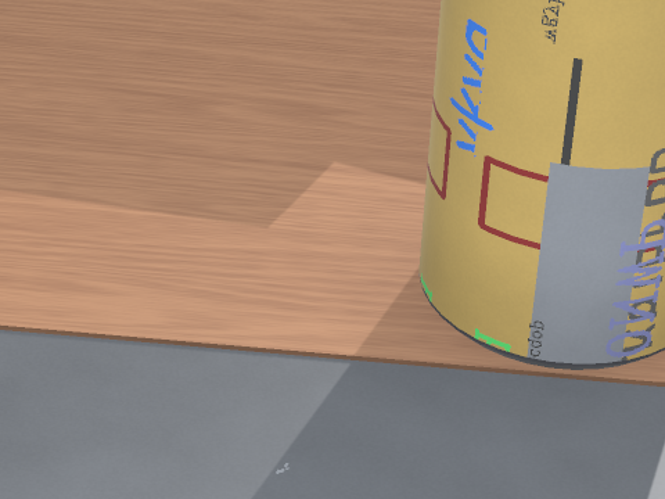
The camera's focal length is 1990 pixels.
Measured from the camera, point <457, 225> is 48 cm away.
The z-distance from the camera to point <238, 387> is 48 cm.
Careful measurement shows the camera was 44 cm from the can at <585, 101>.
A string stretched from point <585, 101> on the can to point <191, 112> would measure 17 cm.
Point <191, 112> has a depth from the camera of 58 cm.
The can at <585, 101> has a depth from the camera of 44 cm.
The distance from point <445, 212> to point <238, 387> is 6 cm.
